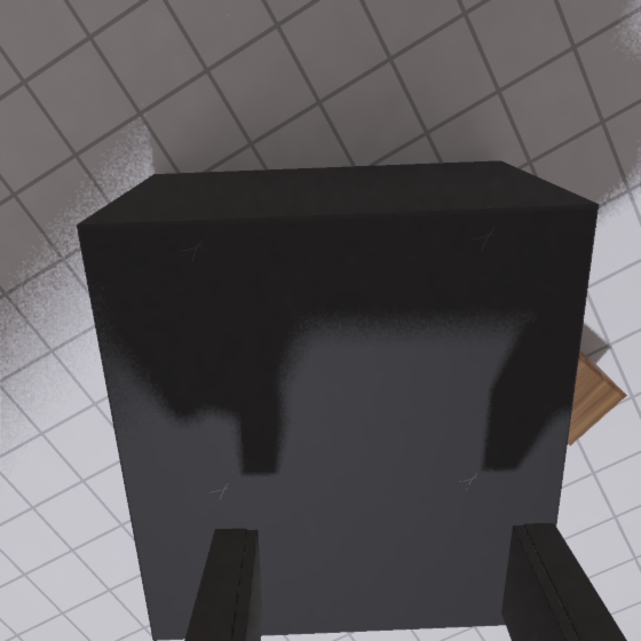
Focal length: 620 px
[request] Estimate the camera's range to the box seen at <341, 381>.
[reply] 14.9 cm or so.
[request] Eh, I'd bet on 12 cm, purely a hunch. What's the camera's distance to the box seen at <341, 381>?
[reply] The depth is 14.9 cm.
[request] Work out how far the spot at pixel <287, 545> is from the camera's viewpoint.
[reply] Estimated at 16.7 cm.
